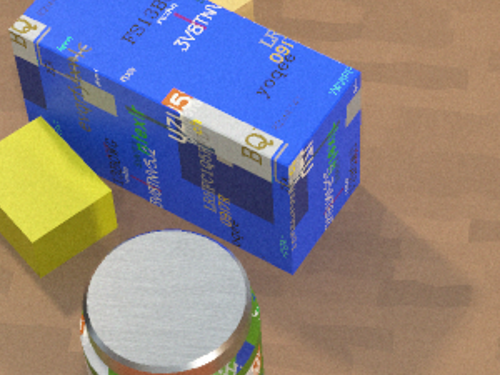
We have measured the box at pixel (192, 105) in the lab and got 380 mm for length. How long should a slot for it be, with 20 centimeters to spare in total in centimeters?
58 centimeters
